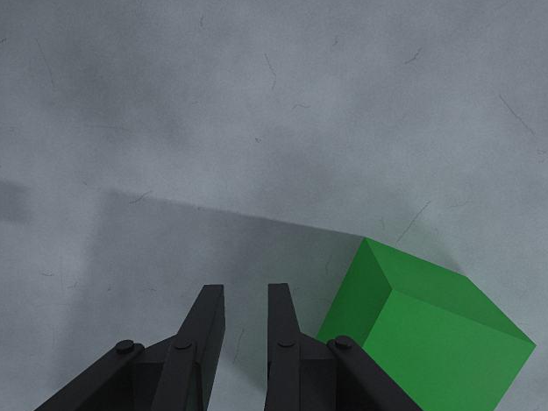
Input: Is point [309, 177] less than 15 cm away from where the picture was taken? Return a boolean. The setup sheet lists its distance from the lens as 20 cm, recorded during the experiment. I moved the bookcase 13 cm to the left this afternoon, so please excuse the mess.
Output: False.
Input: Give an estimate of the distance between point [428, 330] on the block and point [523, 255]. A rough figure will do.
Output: Roughly 9 cm.
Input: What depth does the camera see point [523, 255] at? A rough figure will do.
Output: Roughly 20 cm.
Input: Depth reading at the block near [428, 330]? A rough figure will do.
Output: Roughly 15 cm.
